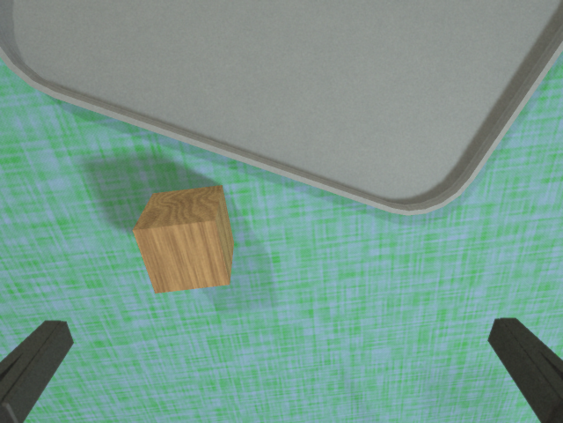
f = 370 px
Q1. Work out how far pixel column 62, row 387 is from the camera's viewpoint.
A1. Roughly 32.2 cm.

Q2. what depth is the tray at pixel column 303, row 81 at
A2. About 20.5 cm from the camera.

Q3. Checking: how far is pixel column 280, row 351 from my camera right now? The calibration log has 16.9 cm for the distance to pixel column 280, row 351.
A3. From what you told me, 16.9 cm.

